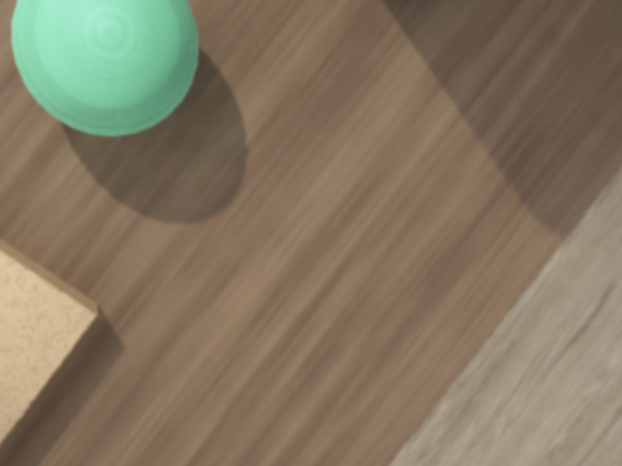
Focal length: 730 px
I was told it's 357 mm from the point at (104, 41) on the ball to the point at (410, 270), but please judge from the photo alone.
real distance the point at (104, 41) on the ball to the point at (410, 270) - 154 mm.
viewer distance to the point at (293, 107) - 281 mm.
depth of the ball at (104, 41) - 206 mm.
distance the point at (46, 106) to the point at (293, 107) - 94 mm.
